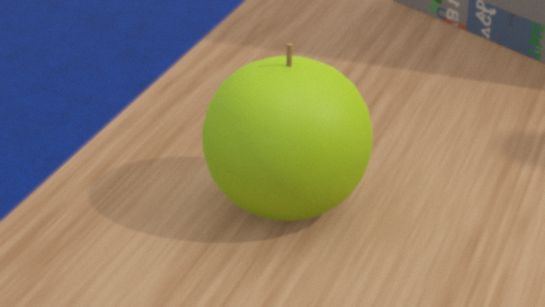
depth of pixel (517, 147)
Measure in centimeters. 62.2 cm
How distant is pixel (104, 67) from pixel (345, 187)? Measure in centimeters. 250.8 cm
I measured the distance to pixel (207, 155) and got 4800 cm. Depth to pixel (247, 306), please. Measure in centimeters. 49.4 cm
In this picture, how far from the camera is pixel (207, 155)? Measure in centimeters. It looks closer to 53.7 cm, so I'd double-check that 4800 cm.
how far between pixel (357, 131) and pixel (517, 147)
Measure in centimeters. 13 cm
